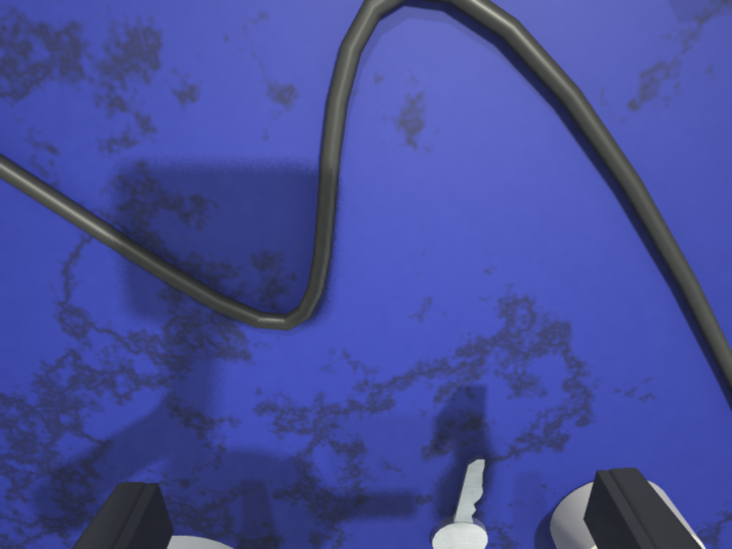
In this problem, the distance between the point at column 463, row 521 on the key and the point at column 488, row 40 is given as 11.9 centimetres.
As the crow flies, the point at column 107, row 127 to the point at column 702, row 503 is 17.5 centimetres.
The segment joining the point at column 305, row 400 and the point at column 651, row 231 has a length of 8.4 centimetres.
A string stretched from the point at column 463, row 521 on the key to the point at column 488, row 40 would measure 11.9 centimetres.
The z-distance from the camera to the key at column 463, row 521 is 12.3 centimetres.
